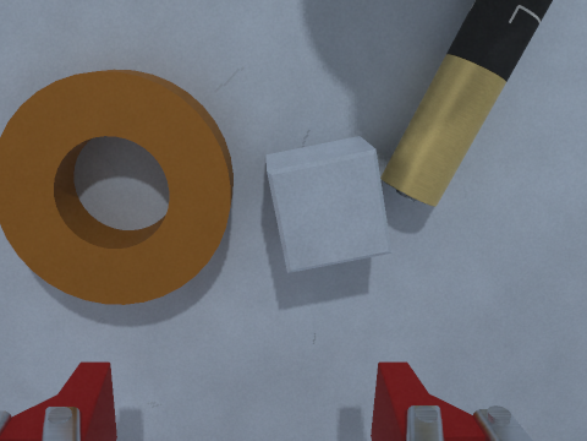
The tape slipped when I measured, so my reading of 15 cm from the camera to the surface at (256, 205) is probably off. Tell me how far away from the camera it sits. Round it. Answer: 19 cm
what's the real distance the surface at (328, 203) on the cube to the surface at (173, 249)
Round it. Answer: 5 cm
